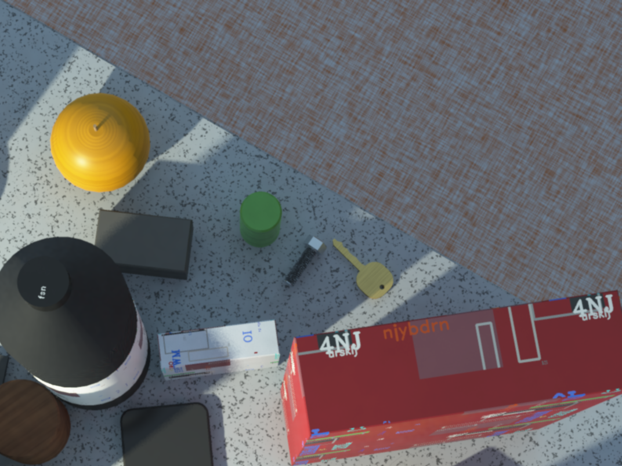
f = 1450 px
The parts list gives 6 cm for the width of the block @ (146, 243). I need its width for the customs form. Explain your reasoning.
Real size ≈ 6.0 cm, as given
So the width is 6.0 cm.
